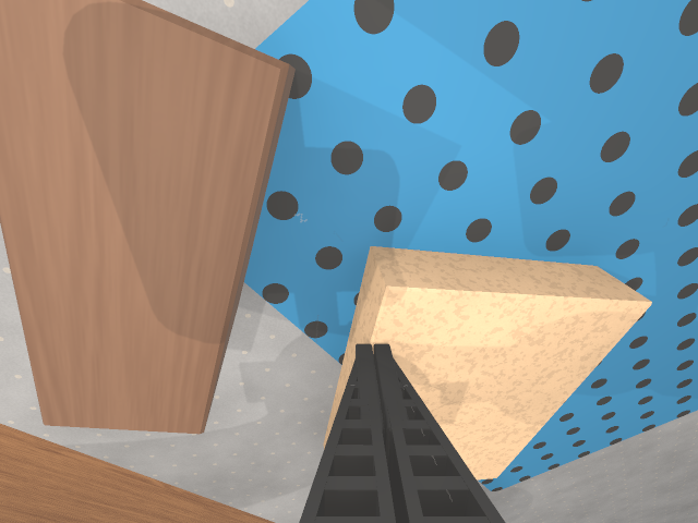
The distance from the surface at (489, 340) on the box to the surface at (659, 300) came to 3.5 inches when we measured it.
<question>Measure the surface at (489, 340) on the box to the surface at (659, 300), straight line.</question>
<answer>Straight-line distance, the surface at (489, 340) on the box to the surface at (659, 300): 3.5 inches.</answer>
